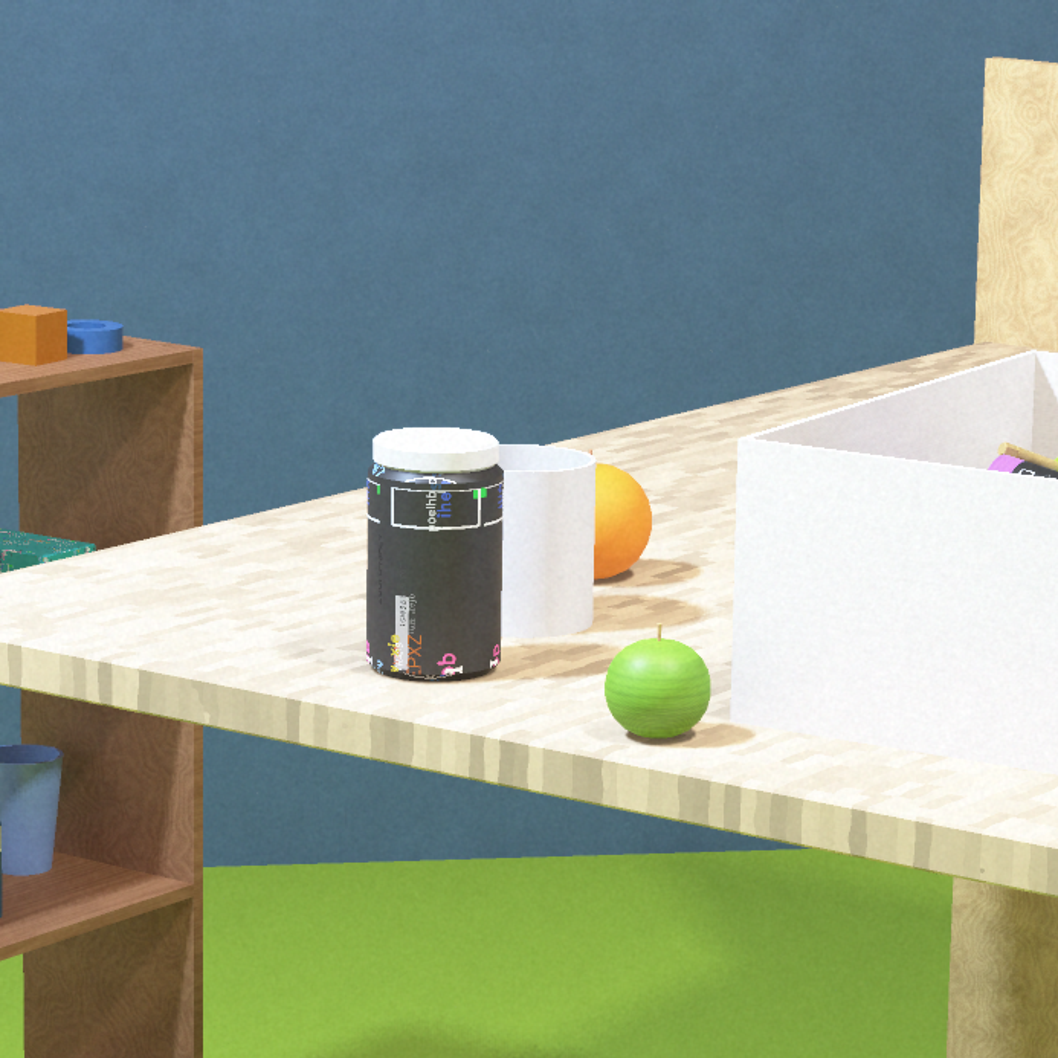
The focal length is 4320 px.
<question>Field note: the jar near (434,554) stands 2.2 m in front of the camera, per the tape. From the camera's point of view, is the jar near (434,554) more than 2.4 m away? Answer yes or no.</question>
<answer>no</answer>
